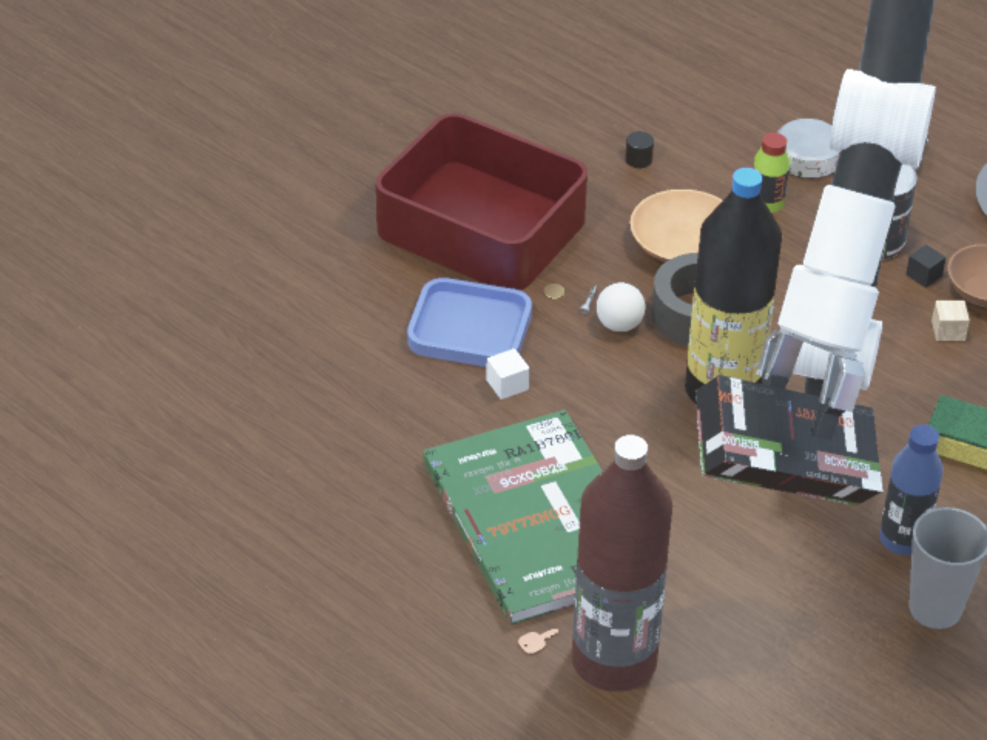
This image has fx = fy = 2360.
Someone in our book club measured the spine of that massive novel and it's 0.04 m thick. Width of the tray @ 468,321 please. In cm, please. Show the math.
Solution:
Depth ≈ 274.5 cm
Edge pixels: (413, 313), (524, 332)
Apparent size = √((524 − 413)² + (332 − 313)²) = 113 px
Physical size = depth × apparent size / focal length = 274.5 × 113 / 2360 = 13.1 cm
